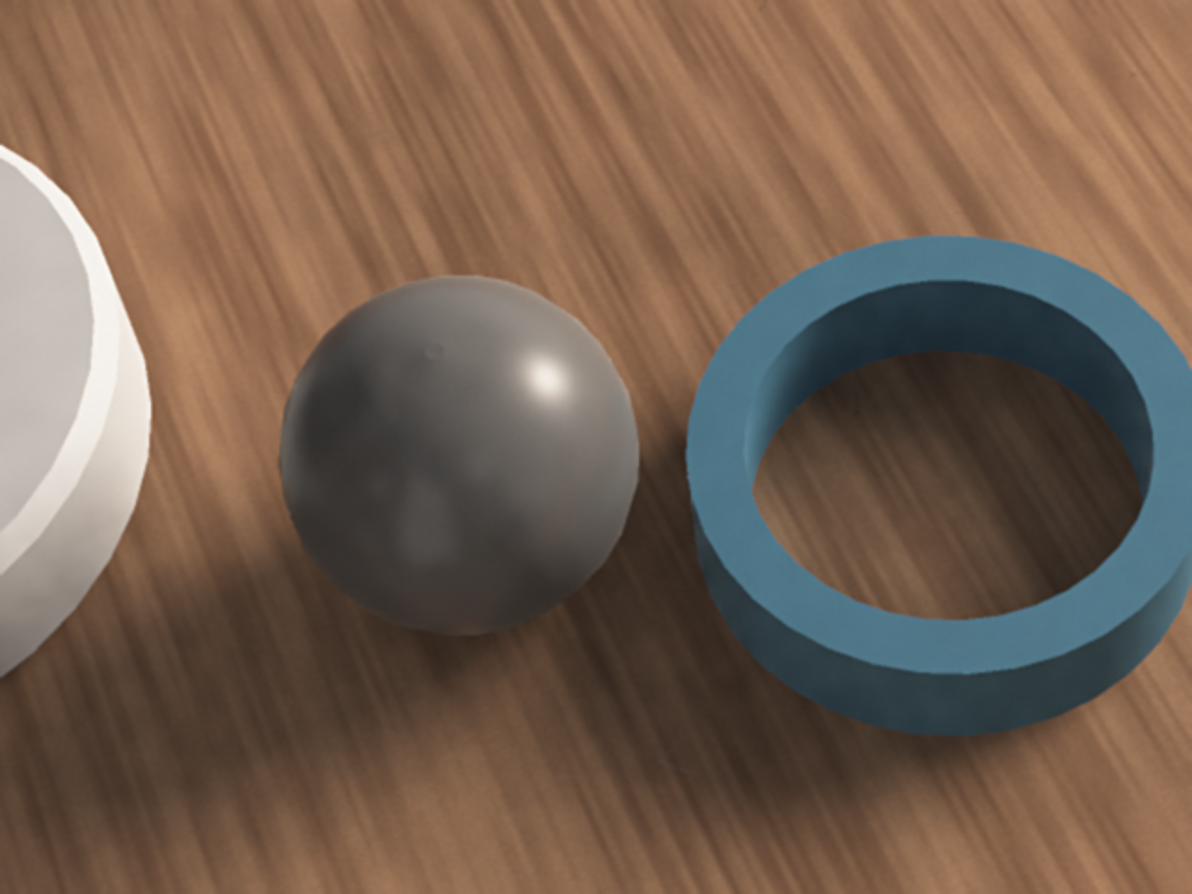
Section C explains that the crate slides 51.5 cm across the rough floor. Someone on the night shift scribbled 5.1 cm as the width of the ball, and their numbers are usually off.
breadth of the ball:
6.5 cm.
